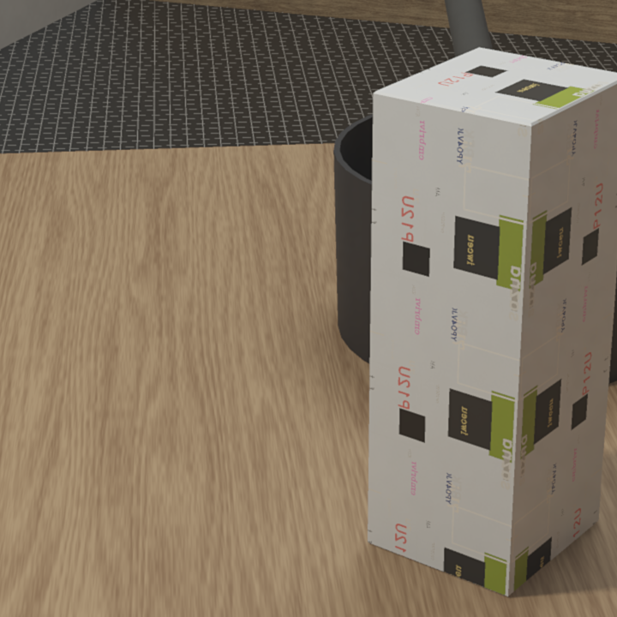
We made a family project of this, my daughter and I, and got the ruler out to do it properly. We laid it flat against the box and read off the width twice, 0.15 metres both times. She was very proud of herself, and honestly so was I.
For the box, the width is 0.15 metres.
